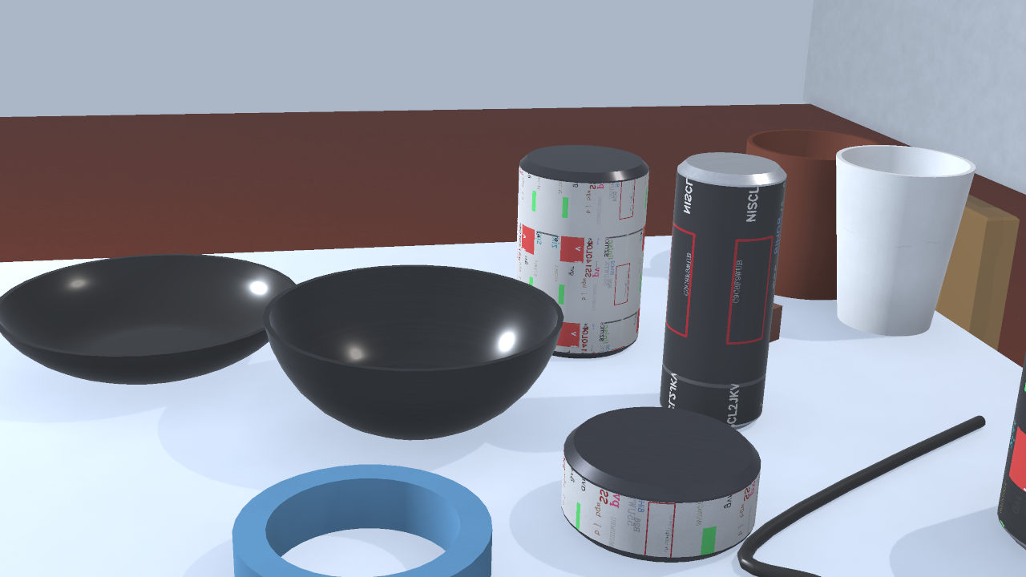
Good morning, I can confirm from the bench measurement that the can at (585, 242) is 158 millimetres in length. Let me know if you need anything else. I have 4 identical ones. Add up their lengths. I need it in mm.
That would be 632mm.
